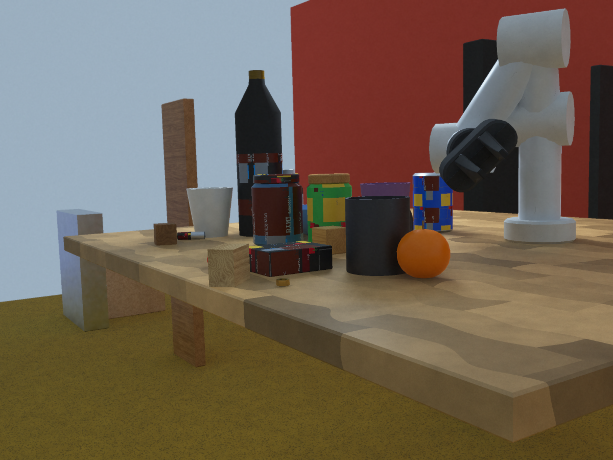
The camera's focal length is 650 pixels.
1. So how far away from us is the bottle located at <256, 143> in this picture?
about 47 inches
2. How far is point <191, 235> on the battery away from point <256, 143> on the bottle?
about 8.2 inches
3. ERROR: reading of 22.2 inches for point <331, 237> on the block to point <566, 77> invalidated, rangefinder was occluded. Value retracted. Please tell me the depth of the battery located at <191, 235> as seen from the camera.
about 46.8 inches
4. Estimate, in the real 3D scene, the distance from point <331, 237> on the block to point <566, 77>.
about 137.9 inches
